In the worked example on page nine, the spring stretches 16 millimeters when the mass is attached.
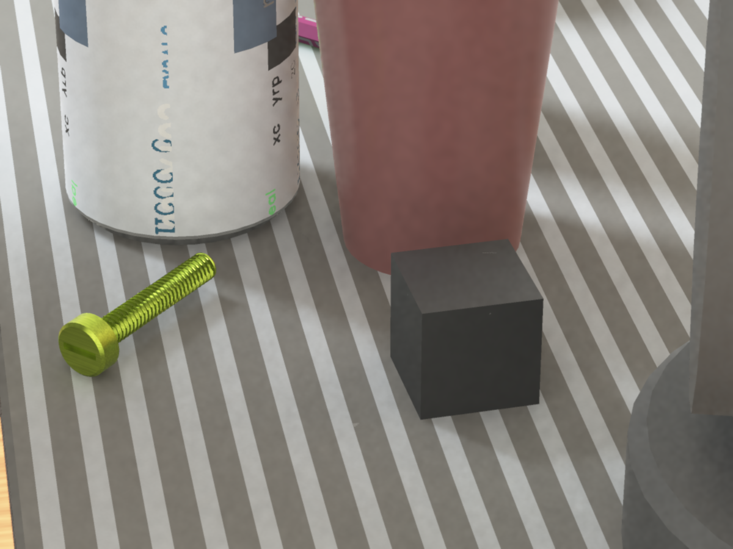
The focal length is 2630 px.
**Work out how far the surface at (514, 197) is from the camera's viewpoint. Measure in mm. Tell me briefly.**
It's about 701 millimeters away.

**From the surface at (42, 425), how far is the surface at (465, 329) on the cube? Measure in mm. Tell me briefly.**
Approximately 106 millimeters.

